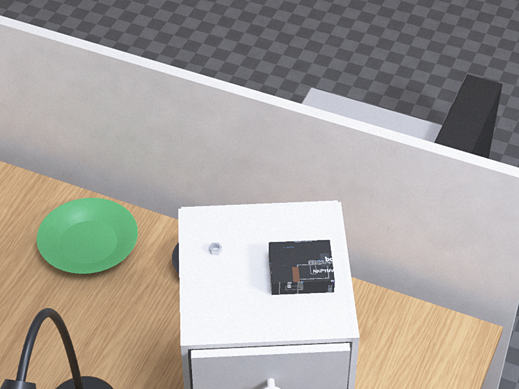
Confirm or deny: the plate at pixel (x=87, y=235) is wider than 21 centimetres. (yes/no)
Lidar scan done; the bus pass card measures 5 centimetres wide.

No.

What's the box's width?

Somewhere near 8 centimetres.

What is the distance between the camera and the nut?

About 173 centimetres.

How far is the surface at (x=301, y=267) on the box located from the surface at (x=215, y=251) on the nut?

About 12 centimetres apart.

